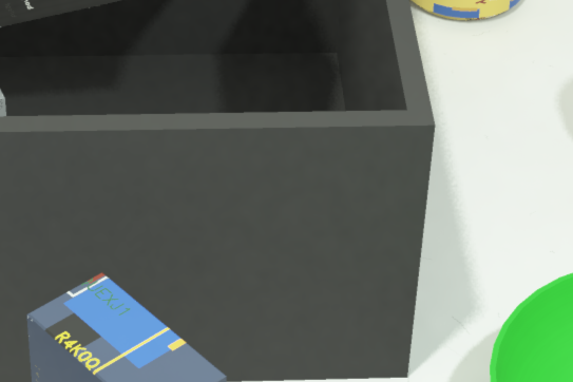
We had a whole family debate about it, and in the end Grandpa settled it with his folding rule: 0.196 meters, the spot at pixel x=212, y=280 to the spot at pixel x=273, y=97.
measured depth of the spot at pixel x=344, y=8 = 0.886 meters
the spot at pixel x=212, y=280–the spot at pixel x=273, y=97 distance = 0.196 meters
